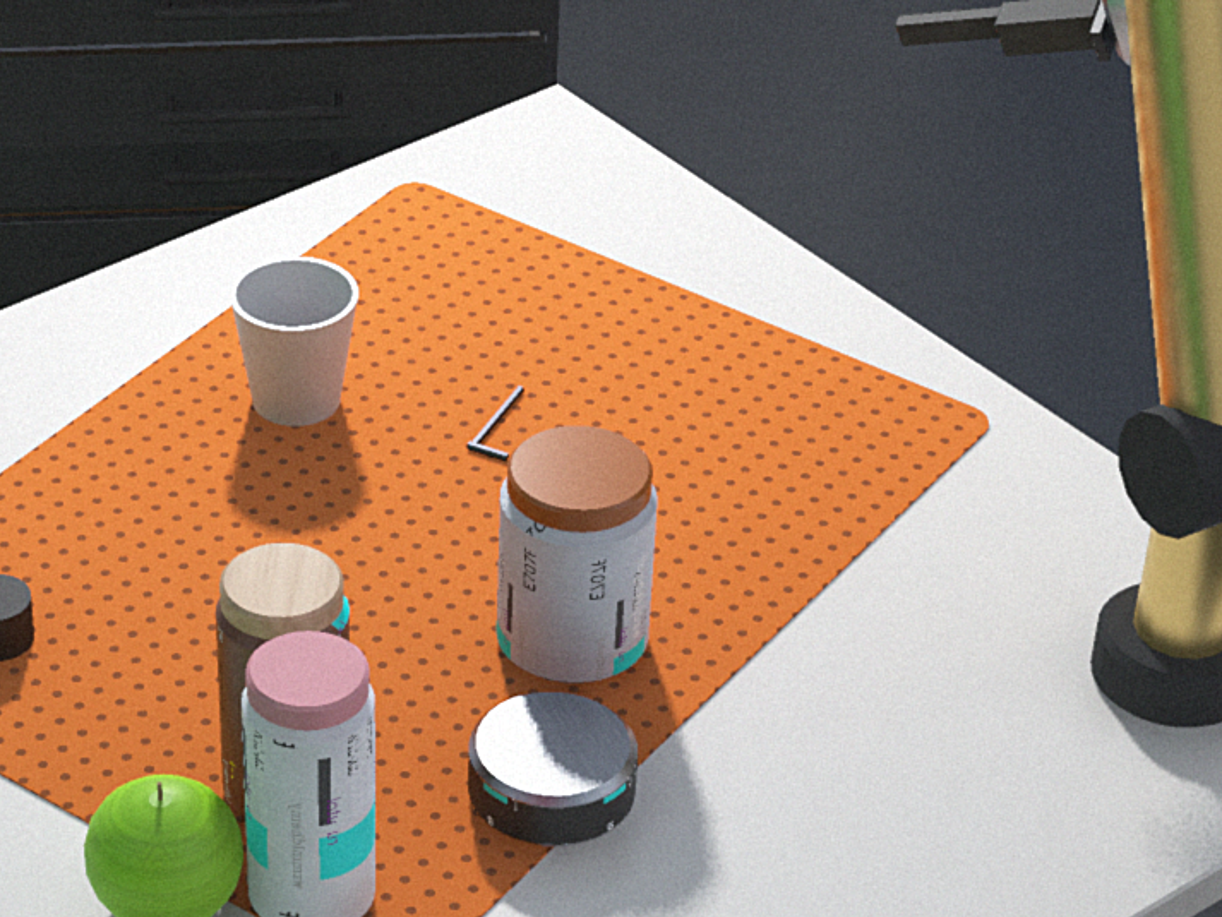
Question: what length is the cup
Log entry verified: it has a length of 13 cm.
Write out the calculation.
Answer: Real size ≈ 13.0 cm (as stated)
There's nothing to calculate: the length is 13.0 cm.
